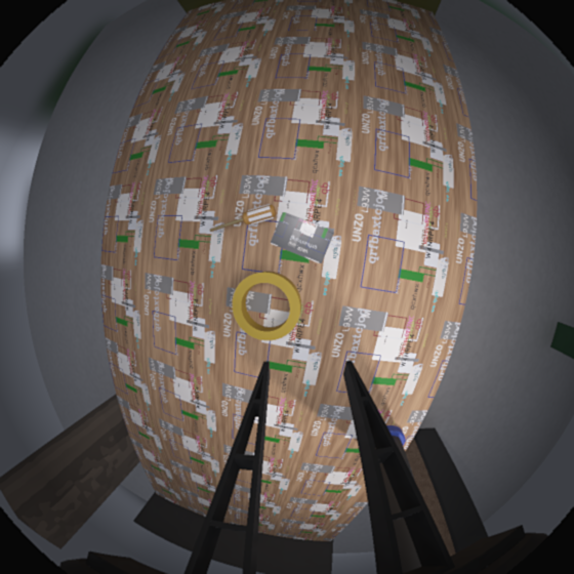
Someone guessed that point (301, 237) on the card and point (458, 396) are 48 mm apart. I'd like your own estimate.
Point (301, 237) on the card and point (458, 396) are 1676 mm apart.
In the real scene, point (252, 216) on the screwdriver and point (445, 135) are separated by 382 mm, point to point.
